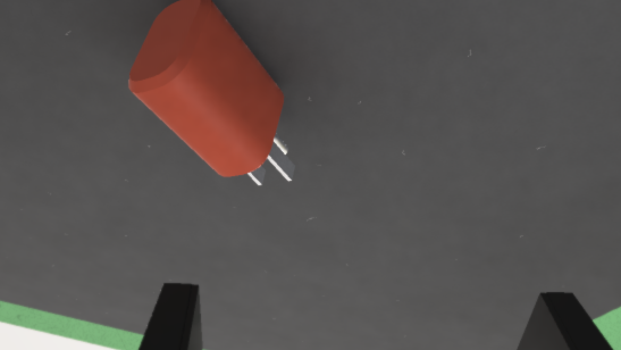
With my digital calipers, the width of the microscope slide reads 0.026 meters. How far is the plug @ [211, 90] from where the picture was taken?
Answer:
Approximately 0.155 meters.
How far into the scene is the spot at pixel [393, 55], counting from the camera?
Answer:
Approximately 0.174 meters.
